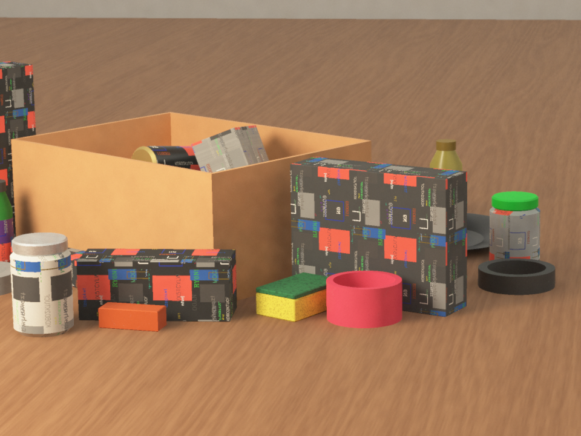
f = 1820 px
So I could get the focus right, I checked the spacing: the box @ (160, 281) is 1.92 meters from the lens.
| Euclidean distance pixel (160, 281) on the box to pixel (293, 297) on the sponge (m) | 0.14 |
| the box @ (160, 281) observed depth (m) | 1.92 |
